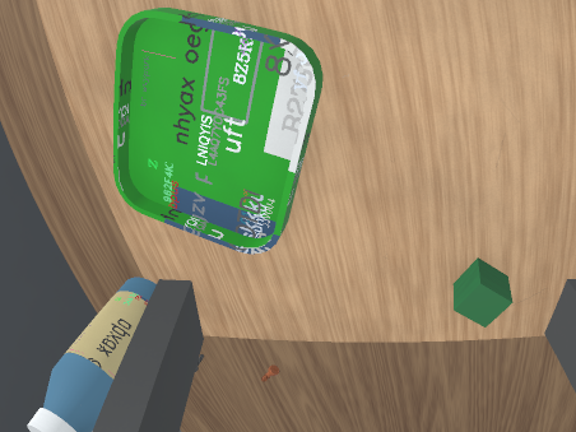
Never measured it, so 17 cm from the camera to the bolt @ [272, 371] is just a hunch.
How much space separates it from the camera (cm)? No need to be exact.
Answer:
27 cm.
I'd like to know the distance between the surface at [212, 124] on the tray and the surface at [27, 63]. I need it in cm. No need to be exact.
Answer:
13 cm.
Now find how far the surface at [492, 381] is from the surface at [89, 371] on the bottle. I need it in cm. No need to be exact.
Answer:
24 cm.
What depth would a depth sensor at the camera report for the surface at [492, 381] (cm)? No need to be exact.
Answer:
23 cm.
